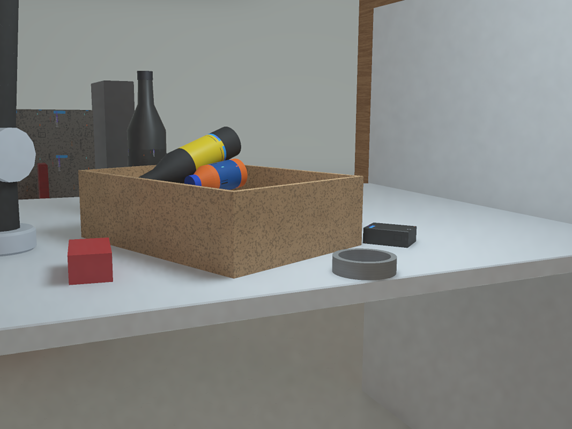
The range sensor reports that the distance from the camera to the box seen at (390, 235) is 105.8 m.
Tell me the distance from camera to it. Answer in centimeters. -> 105.8 m can't be right. It looks like about 105.8 cm.
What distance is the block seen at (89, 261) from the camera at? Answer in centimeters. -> The camera is 81.6 cm from the block seen at (89, 261).
